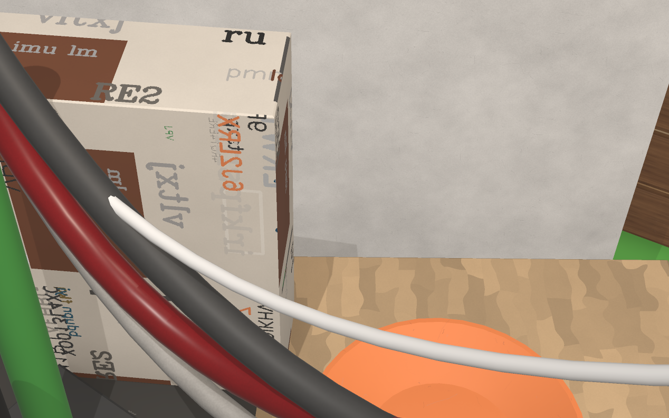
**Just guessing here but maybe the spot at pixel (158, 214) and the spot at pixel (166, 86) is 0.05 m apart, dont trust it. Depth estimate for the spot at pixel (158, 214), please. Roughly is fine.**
About 0.51 m

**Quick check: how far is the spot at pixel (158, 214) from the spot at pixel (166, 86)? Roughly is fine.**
About 0.07 m

